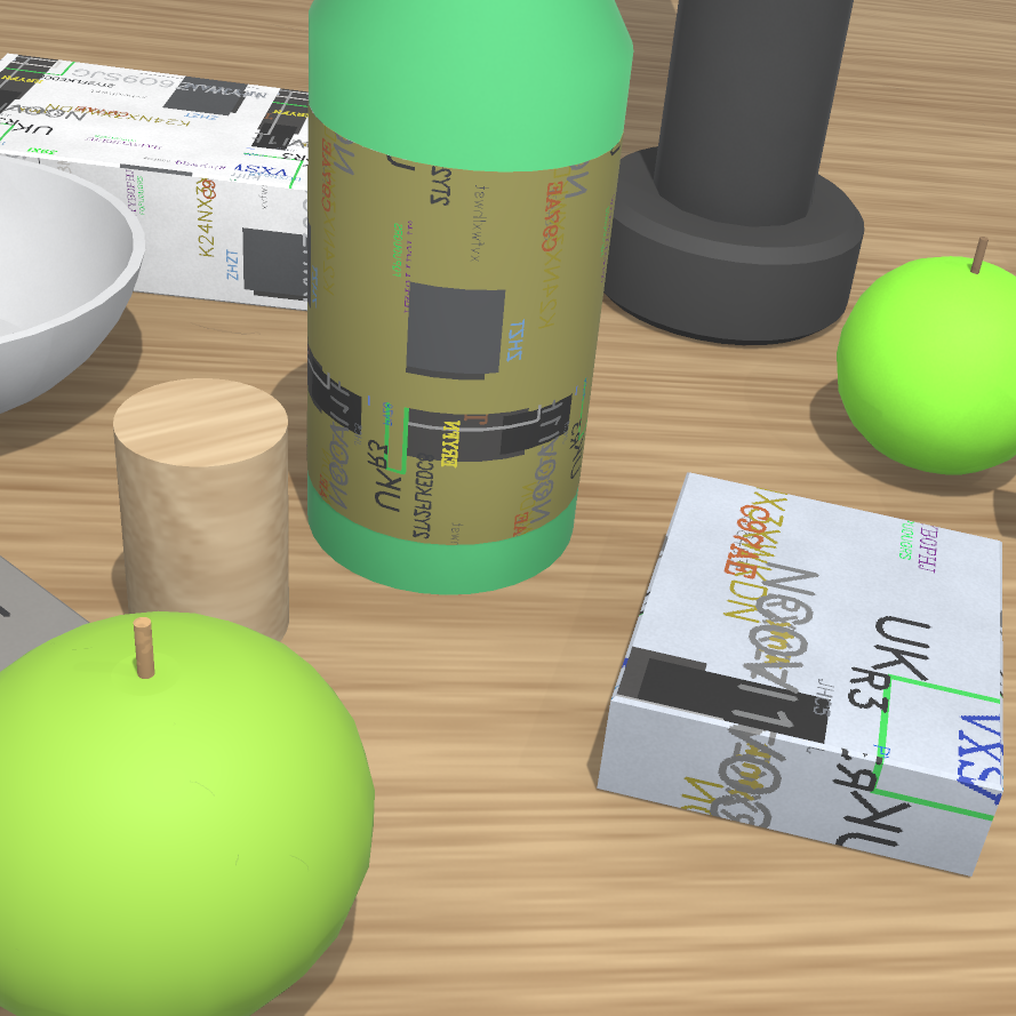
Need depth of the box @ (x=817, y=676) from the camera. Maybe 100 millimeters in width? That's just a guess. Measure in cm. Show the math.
True size ≈ 7.9 cm
Edge pixels: (635, 626), (1002, 712)
Size in pixels = √((1002 − 635)² + (712 − 626)²) = 377 px
Focal length ≈ 1480 px
Depth = focal length × true size / size in pixels = 1480 × 7.9 / 377 = 31.0 cm
